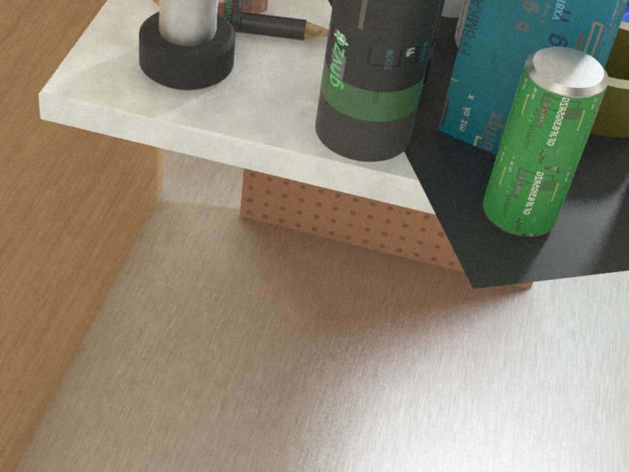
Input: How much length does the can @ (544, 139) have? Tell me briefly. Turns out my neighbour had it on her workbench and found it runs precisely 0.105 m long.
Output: 0.105 m.
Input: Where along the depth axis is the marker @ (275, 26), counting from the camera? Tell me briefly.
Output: Depth: 0.683 m.
